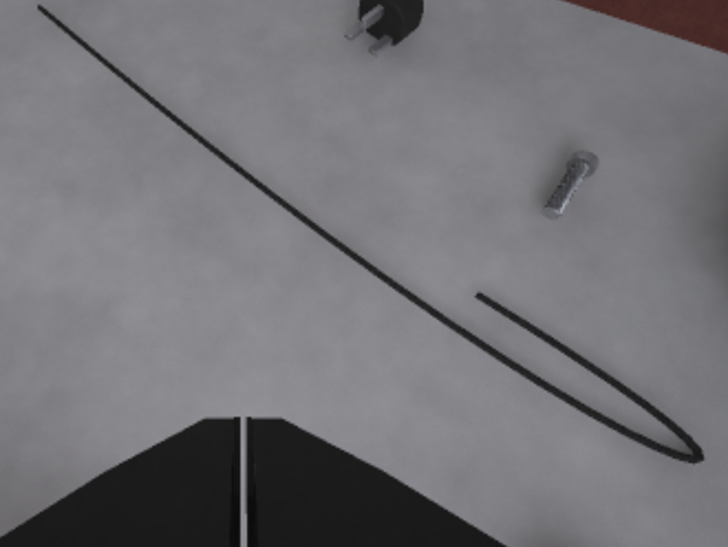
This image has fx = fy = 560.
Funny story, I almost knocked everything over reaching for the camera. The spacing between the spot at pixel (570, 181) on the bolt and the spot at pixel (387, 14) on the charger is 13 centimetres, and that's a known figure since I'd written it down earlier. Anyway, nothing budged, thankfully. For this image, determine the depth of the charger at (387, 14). The camera is 31.5 centimetres from the charger at (387, 14).
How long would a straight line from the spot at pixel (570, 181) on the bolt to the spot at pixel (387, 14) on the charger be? 13 centimetres
